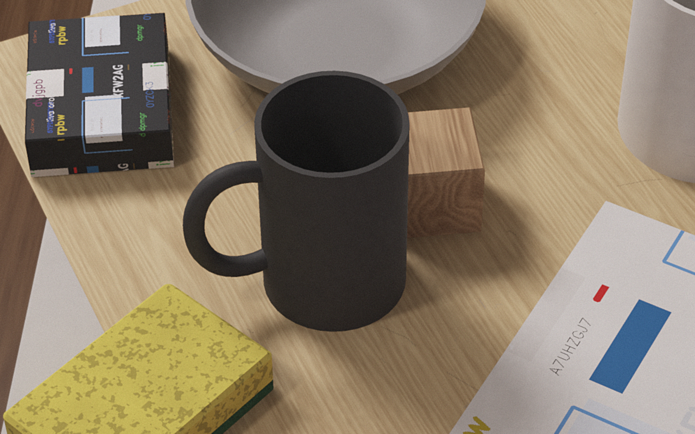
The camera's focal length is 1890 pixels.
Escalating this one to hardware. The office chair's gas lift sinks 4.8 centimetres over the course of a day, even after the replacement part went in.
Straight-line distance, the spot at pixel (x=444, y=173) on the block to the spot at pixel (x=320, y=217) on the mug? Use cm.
9
